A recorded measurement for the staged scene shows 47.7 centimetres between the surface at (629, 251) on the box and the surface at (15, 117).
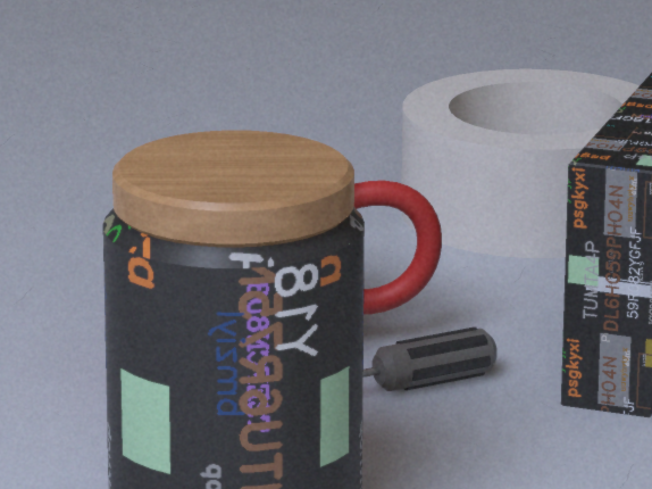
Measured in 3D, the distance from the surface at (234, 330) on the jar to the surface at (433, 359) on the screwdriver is 20.8 centimetres.
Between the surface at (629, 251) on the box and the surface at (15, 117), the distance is 47.7 centimetres.
